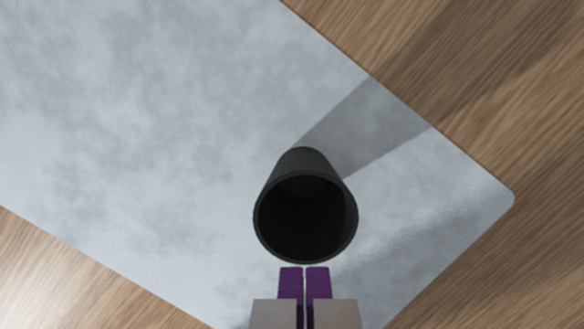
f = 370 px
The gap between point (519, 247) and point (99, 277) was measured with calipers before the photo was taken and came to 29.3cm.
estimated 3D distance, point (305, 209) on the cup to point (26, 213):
18.5cm
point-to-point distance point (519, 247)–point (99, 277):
29.3cm
